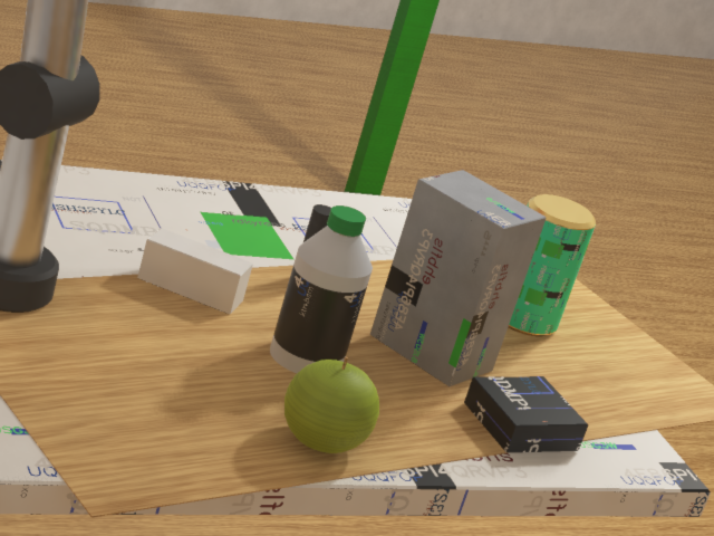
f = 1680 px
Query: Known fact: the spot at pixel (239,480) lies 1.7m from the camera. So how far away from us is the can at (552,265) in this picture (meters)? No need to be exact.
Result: 2.1
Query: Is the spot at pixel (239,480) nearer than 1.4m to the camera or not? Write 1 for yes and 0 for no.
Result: 0
